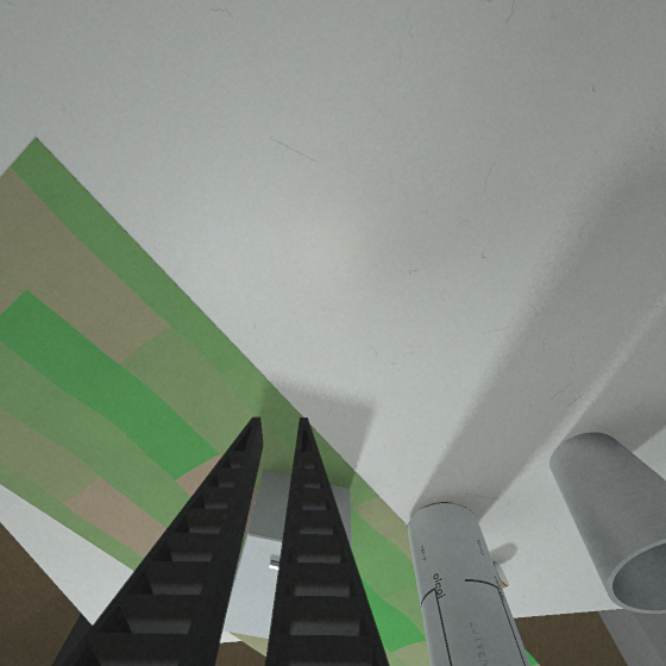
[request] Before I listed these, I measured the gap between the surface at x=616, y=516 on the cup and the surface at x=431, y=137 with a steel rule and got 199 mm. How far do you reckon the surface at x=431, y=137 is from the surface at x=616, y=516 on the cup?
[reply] 199 mm
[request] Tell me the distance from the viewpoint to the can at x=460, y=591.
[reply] approximately 204 mm
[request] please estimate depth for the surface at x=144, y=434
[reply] approximately 237 mm
